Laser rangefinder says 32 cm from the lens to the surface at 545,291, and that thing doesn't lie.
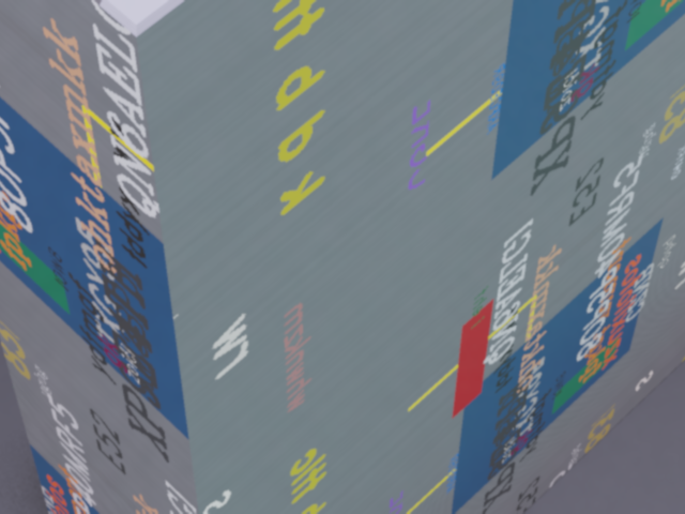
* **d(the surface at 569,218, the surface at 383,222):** 6 cm
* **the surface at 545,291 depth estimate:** 32 cm
